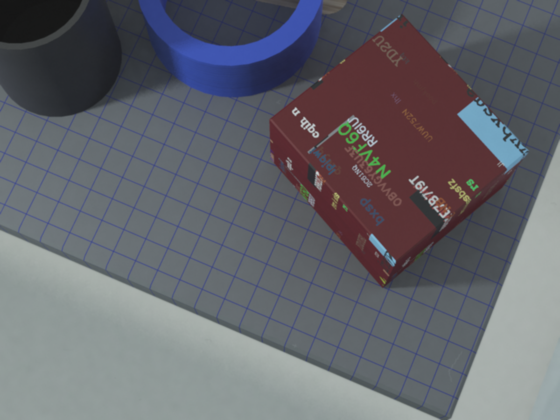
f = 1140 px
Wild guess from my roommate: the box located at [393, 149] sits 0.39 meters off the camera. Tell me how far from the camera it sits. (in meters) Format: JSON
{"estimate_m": 0.539}
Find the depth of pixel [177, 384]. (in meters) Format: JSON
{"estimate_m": 1.305}
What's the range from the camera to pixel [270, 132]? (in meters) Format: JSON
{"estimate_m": 0.562}
